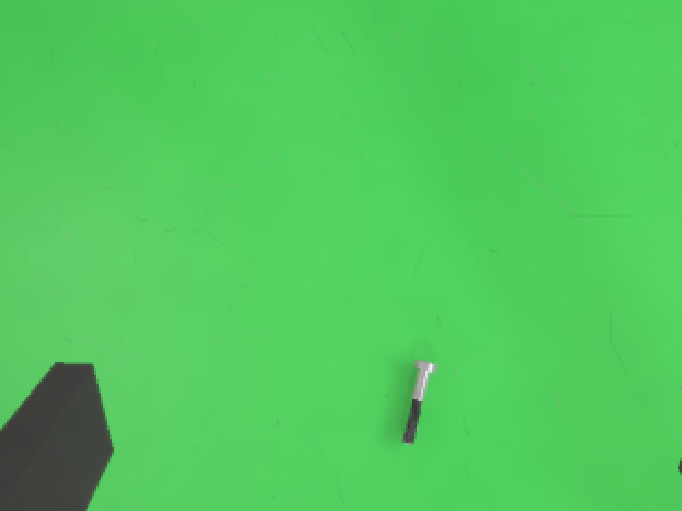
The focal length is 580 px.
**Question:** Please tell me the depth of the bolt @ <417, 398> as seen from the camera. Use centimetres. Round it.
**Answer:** 35 cm

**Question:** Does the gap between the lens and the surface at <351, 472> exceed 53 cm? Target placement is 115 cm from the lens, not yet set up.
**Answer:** no

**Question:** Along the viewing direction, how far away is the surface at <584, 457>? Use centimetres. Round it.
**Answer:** 34 cm

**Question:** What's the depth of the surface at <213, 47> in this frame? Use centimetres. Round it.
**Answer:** 46 cm

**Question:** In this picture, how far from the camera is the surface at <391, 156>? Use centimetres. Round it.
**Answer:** 40 cm

